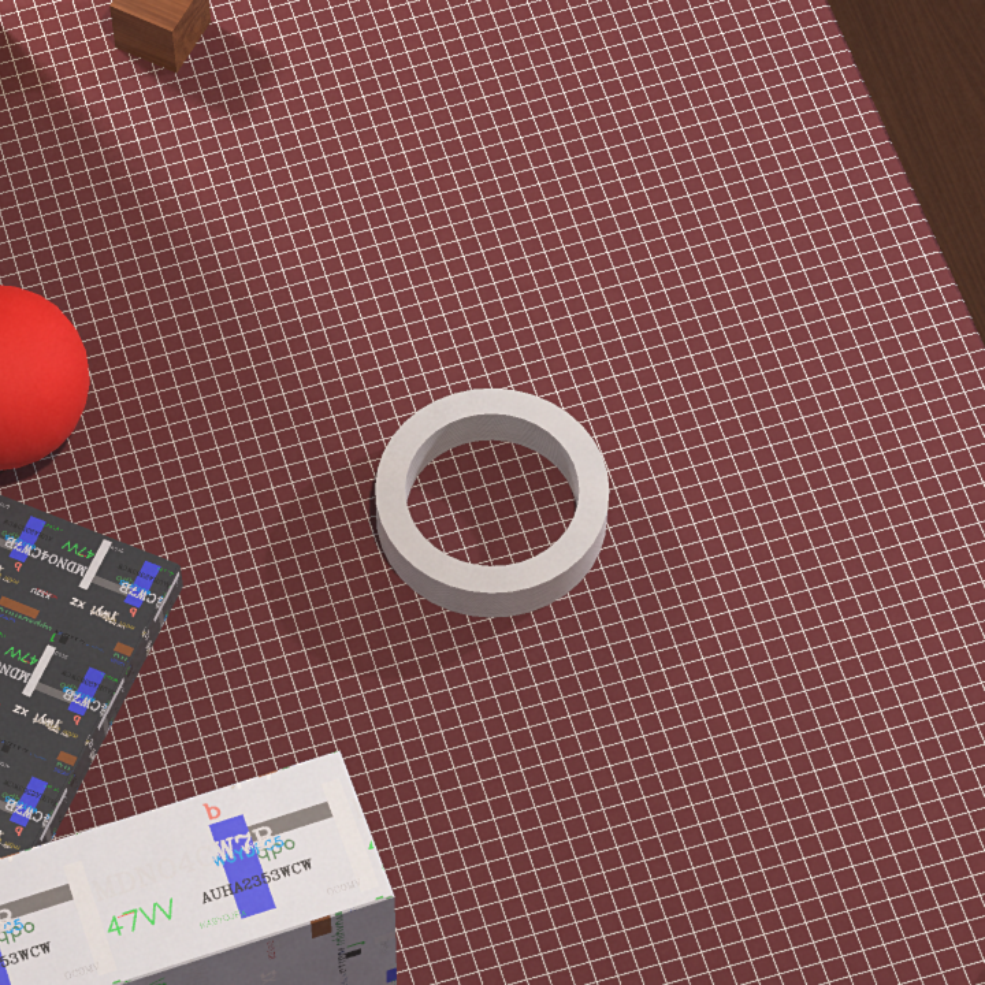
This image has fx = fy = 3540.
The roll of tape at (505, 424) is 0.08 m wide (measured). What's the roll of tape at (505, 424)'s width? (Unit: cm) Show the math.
Physical span = 8.0 cm (given)
No estimate is needed, so the answer is 8.0 cm.
